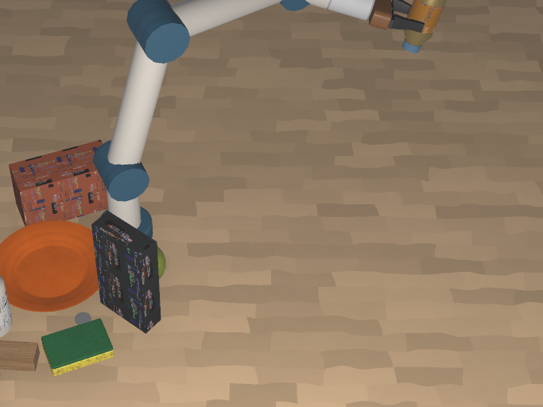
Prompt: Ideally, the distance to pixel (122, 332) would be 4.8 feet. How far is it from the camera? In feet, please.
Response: around 5.2 feet

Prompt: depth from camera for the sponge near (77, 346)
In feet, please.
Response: around 5 feet

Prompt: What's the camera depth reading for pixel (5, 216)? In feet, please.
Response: around 5.7 feet

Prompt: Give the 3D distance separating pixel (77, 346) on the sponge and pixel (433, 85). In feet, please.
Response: around 3 feet

